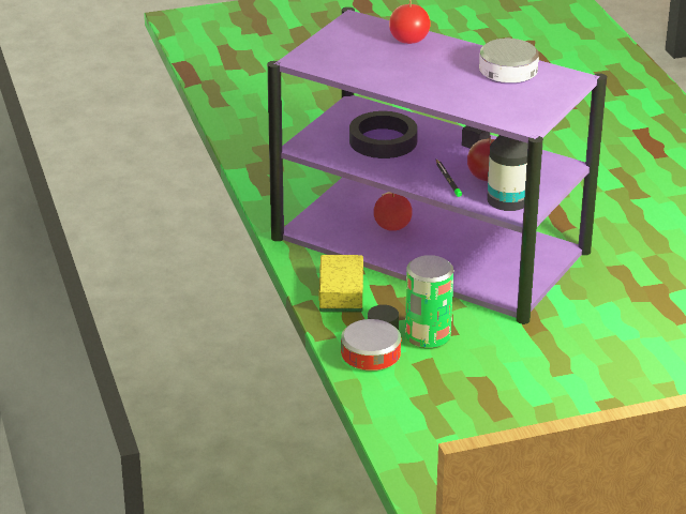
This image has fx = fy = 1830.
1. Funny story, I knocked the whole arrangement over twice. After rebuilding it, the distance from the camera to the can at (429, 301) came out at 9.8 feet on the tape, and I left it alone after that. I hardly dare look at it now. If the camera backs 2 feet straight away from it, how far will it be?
11.8 feet
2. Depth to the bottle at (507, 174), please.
9.9 feet
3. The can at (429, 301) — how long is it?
0.5 feet
